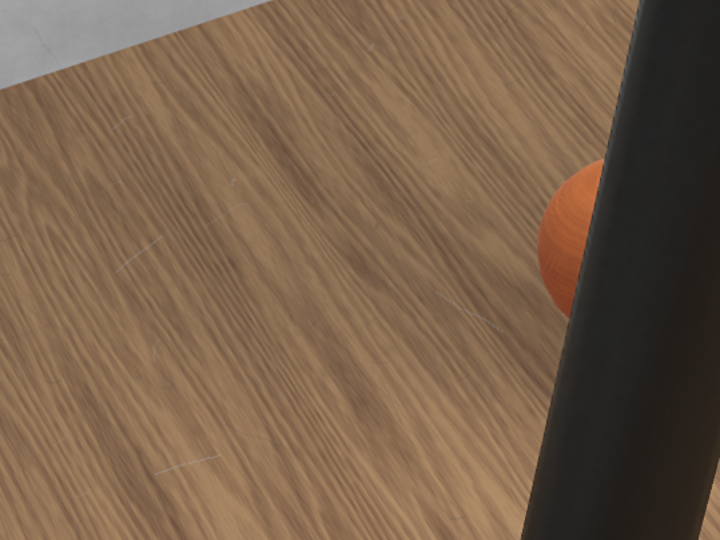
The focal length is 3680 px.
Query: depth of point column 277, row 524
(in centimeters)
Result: 147.7
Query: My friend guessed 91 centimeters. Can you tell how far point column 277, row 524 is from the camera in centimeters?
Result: 147.7
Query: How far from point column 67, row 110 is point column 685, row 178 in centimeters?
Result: 71.6
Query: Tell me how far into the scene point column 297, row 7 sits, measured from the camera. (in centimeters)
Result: 179.5
